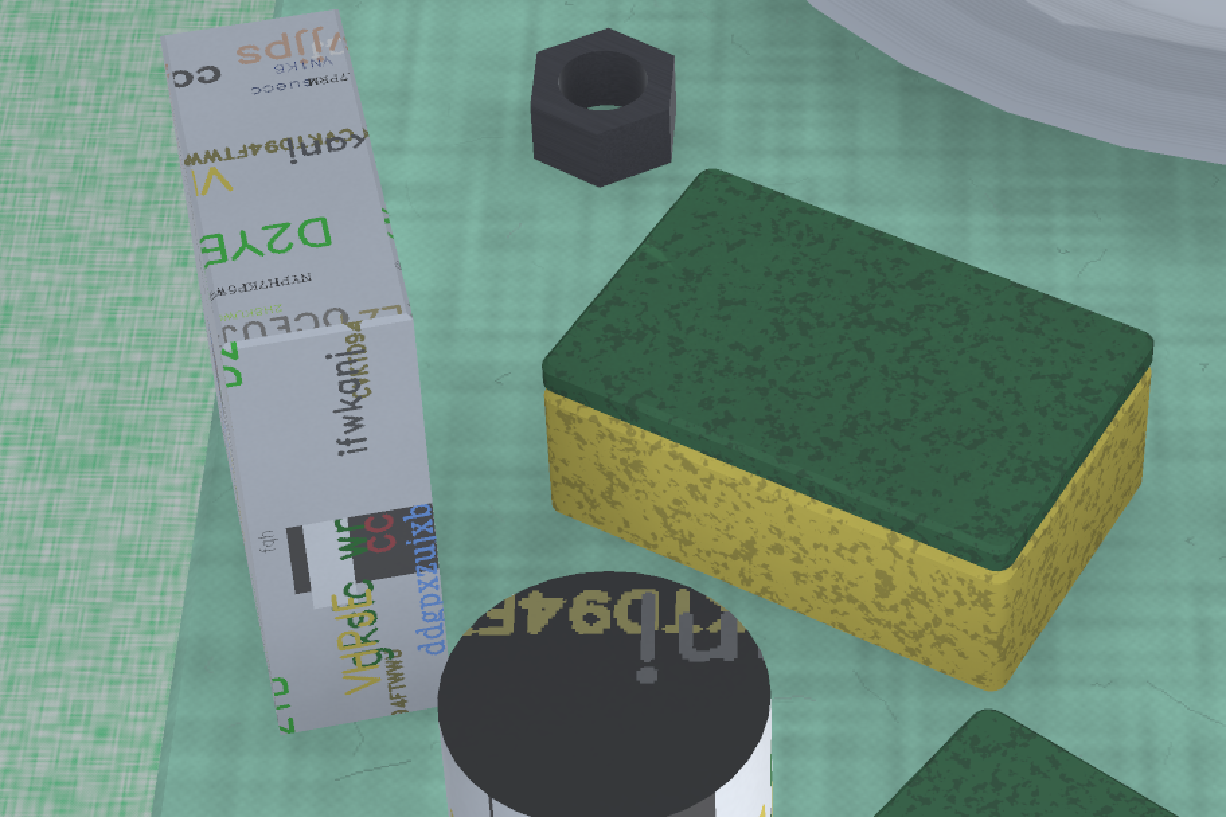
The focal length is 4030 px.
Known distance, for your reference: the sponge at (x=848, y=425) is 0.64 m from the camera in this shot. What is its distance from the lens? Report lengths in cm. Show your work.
Depth: about 64.0 cm, as given
Answer: 64.0 cm
